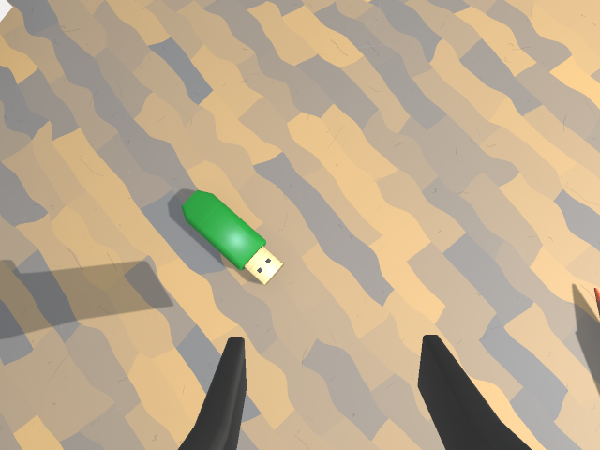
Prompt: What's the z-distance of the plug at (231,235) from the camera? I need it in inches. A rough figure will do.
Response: about 7 inches

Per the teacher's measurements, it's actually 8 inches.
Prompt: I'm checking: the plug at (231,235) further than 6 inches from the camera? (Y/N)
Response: Y

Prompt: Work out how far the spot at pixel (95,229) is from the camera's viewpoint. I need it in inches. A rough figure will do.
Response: about 8 inches

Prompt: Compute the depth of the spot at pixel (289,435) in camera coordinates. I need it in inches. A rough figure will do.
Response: about 8 inches

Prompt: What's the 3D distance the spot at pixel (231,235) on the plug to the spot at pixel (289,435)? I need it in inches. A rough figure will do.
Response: about 4 inches

